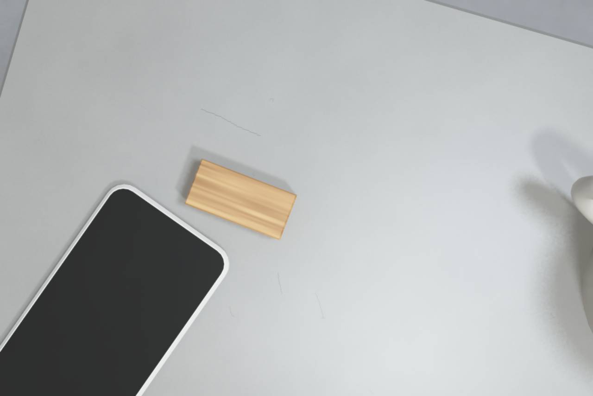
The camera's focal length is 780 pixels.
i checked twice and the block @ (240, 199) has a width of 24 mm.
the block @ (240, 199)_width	24 mm.
